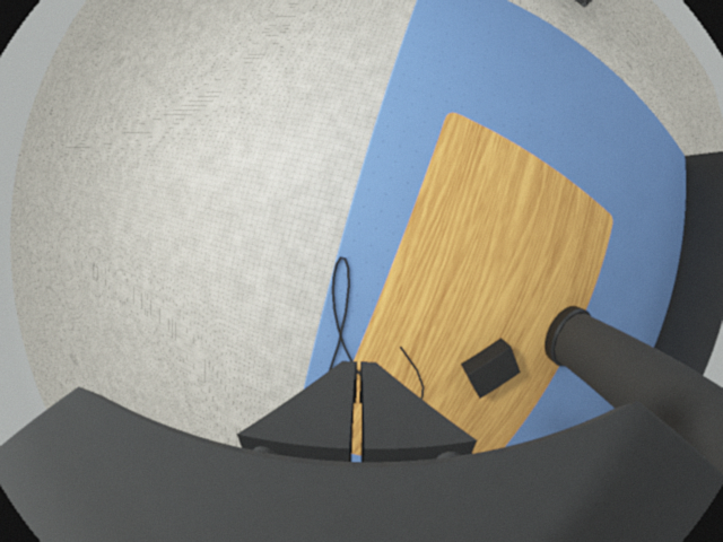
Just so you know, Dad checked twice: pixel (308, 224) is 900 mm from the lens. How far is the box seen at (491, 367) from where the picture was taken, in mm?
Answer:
265 mm.
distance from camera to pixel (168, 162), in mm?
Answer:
863 mm.
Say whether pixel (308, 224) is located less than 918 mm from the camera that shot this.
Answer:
Yes.
